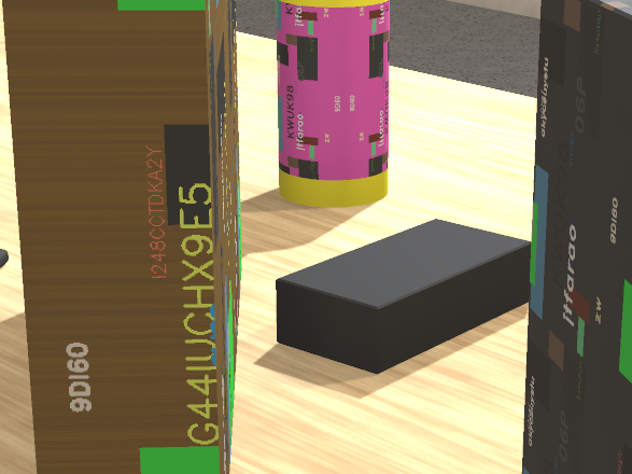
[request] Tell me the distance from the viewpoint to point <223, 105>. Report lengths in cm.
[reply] 55.9
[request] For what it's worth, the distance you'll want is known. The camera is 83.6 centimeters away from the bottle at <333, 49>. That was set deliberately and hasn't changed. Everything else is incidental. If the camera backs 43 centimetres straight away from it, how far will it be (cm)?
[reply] 126.6
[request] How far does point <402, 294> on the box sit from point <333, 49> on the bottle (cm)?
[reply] 22.3
